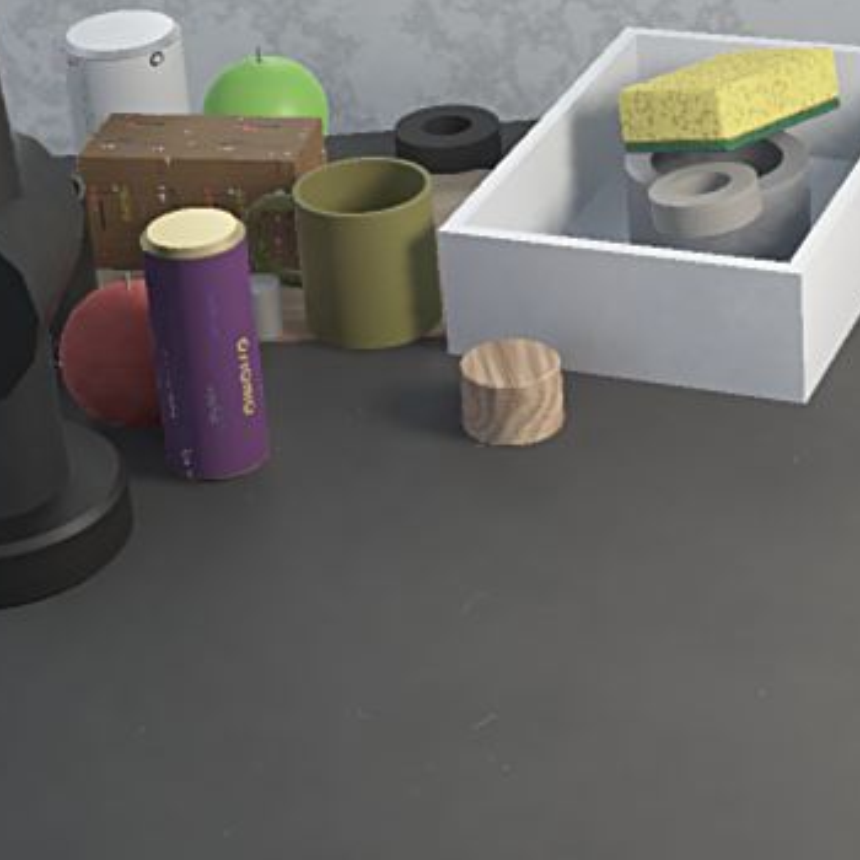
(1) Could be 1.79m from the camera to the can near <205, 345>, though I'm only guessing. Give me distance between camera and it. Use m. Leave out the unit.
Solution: 1.43
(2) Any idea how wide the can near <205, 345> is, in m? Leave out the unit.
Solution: 0.05
